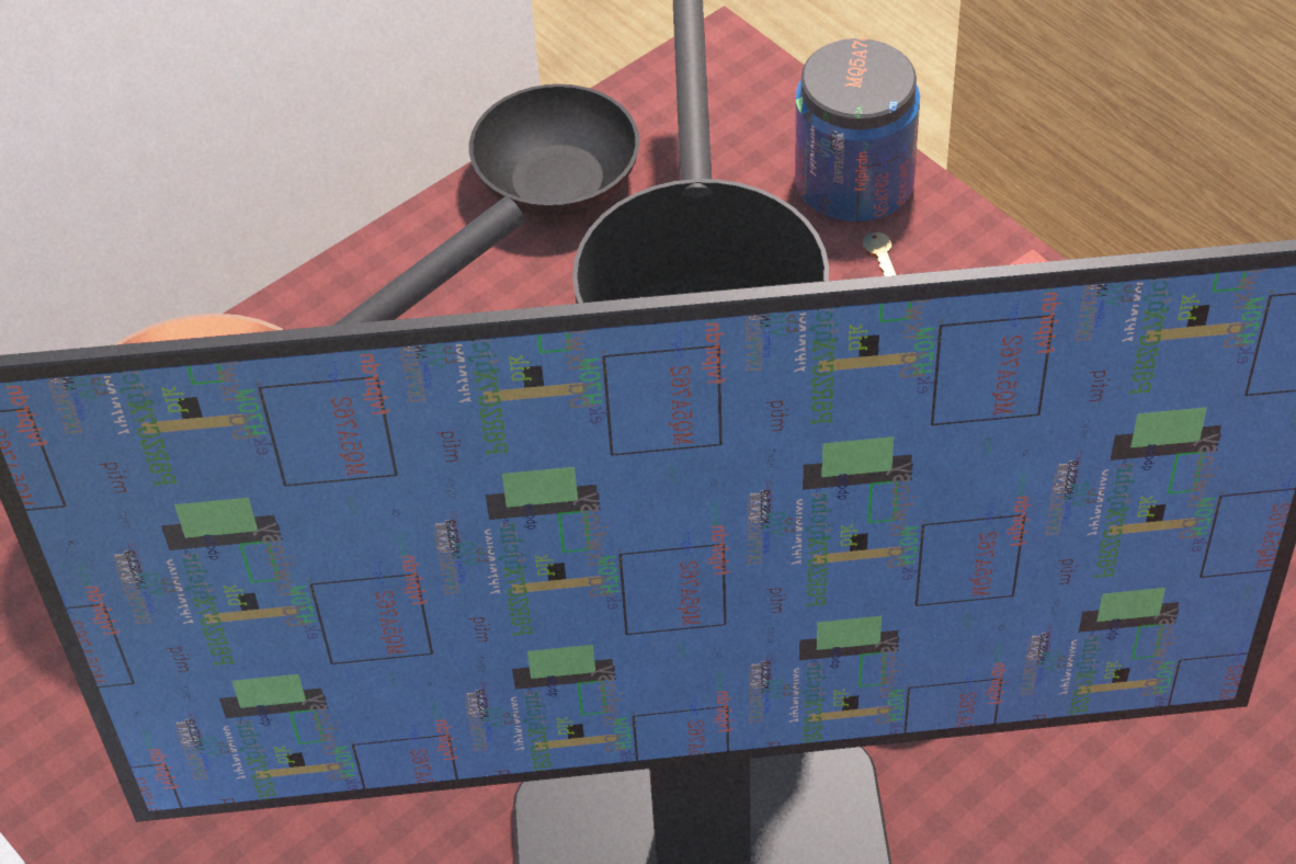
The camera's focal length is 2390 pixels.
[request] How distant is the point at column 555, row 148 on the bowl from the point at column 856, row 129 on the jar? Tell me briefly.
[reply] Estimated: 0.25 m.
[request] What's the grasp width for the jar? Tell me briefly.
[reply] About 0.09 m.
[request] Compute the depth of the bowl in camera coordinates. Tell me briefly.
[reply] The depth is 1.78 m.
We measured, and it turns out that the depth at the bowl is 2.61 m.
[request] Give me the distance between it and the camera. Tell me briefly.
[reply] The stated value is 2.61 m.
